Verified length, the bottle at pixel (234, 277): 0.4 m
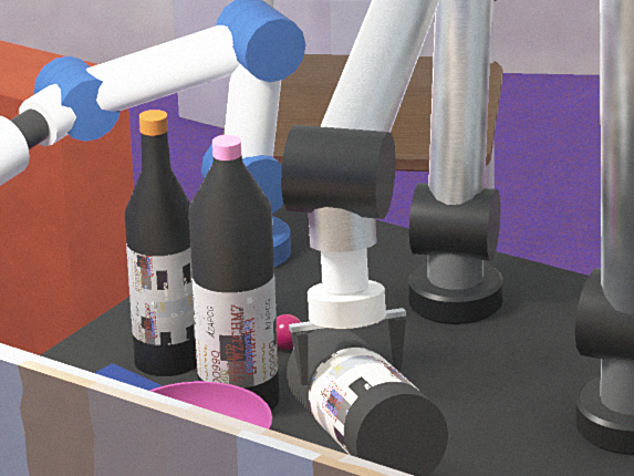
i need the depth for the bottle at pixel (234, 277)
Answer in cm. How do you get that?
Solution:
True size ≈ 40.0 cm, as given
Endpoints: (226, 135), (238, 385)
Size in the image = √((238 − 226)² + (385 − 135)²) = 250 px
Focal length ≈ 2490 px
Depth = focal length × true size ÷ size in the image = 2490 × 40.0 ÷ 250 = 398.4 cm
